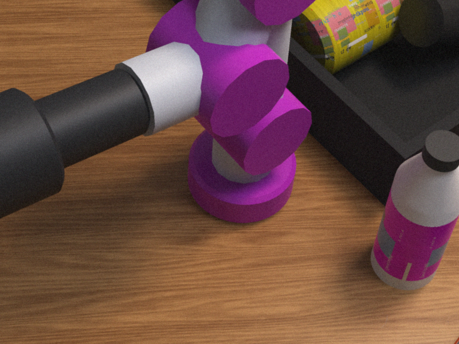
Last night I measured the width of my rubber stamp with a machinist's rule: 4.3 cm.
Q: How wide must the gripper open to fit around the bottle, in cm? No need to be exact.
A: 6 cm.
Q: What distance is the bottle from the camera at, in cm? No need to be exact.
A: 83 cm.
